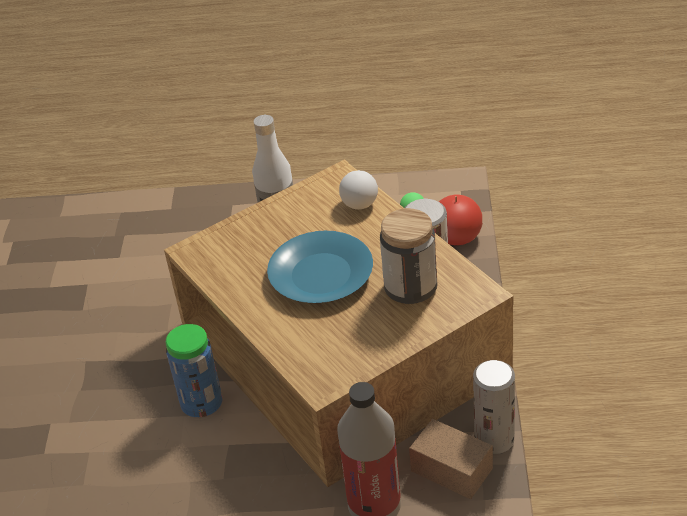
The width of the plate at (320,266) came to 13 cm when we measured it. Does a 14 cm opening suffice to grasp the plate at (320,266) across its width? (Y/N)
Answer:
Y
